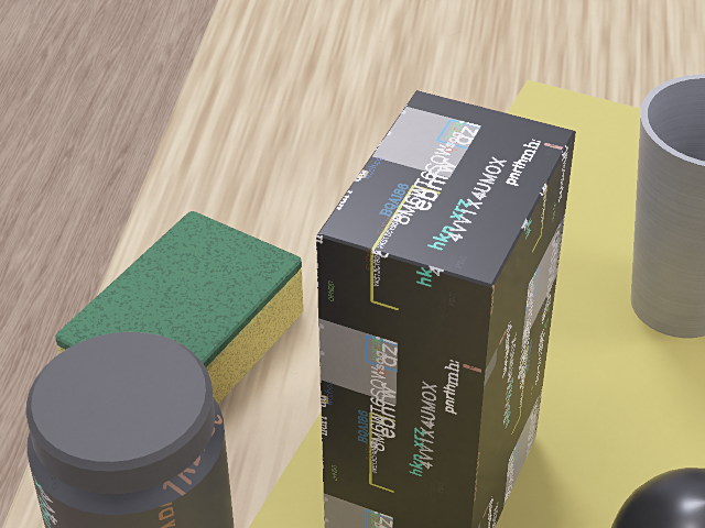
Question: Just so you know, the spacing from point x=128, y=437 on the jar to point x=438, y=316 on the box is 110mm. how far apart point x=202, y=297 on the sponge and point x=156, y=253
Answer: 38mm

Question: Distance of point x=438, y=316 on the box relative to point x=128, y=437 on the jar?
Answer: 110mm

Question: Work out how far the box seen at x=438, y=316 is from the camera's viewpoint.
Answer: 472mm

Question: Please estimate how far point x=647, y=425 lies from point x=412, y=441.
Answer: 157mm

